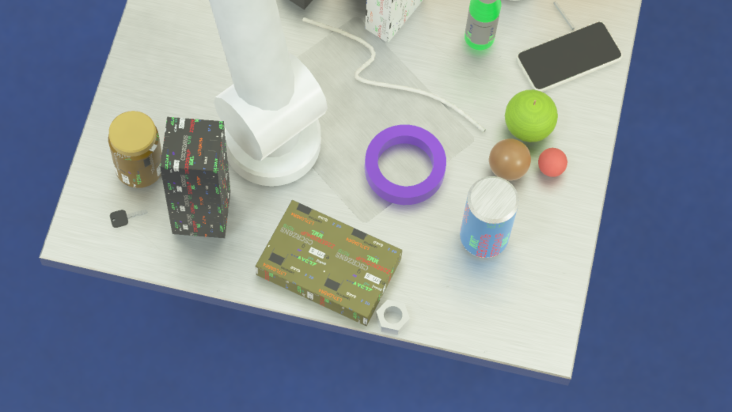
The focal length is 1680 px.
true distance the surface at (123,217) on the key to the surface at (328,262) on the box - 0.29 metres
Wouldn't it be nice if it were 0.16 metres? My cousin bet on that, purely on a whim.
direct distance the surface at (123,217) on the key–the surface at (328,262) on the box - 0.29 metres
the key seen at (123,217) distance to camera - 2.23 metres
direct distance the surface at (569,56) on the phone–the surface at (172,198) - 0.61 metres
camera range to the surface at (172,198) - 2.12 metres
